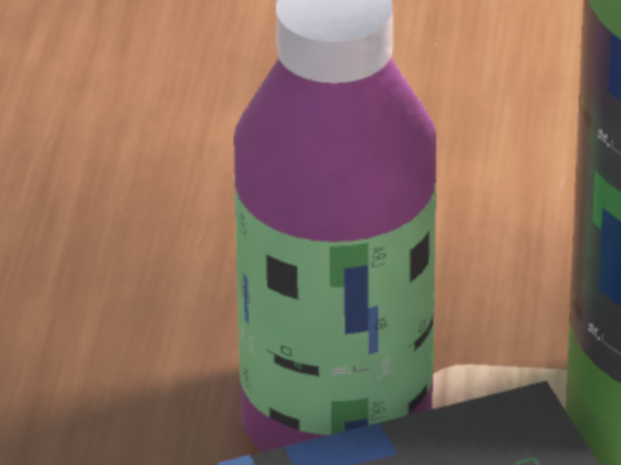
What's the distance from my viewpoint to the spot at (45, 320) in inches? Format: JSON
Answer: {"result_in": 43.2}
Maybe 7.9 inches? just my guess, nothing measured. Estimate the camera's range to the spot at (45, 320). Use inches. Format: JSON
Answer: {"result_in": 43.2}
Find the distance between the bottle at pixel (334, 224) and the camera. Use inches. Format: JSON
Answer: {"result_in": 38.9}
